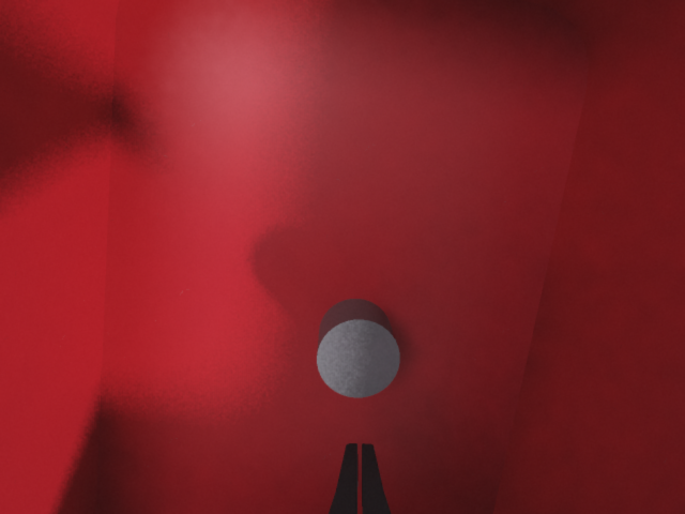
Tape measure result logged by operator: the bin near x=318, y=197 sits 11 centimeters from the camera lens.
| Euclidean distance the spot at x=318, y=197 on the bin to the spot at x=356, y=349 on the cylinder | 3 centimeters |
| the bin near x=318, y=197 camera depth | 11 centimeters |
